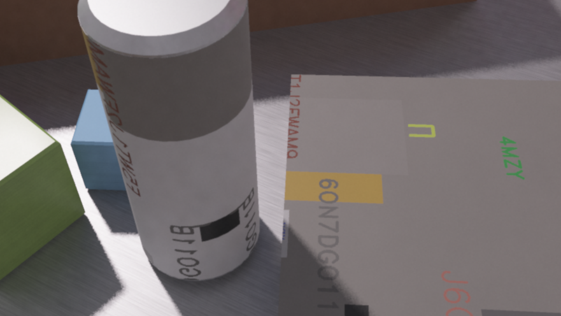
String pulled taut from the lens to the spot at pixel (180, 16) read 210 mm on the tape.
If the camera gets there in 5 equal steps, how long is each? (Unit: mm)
42 mm
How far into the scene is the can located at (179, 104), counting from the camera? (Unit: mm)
221 mm
